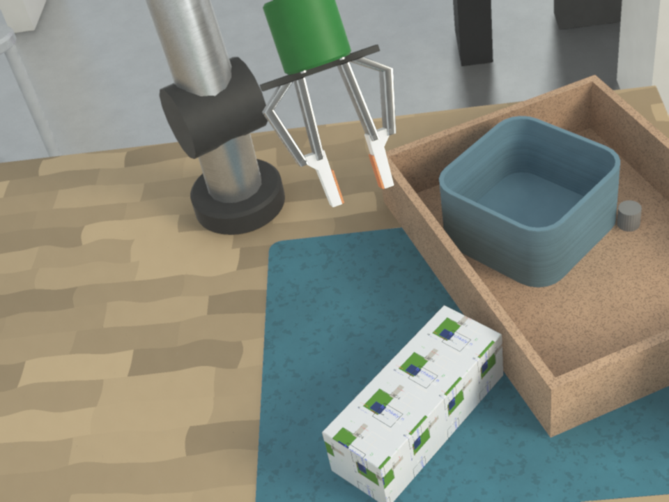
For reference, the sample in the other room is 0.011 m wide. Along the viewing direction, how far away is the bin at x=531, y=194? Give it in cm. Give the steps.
True size ~ 19.1 cm
Edges: (454, 160), (604, 235)
Size in the image = sqrt((604 - 454)**2 + (235 - 160)**2) = 168 px
Focal length ~ 990 px
Depth = focal length * true size / size in the image = 990 * 19.1 / 168 = 112.6 cm
